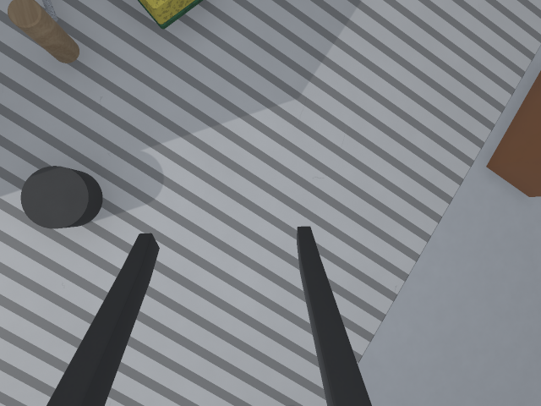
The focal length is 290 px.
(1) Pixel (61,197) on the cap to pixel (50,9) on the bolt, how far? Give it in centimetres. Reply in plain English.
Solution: About 15.7 cm, straight-line.
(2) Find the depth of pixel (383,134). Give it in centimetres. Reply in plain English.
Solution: Pixel (383,134) sits about 28.2 cm away.
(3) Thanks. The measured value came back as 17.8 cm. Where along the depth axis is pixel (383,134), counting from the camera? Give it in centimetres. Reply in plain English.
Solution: 17.8 cm, going by the figure you gave.
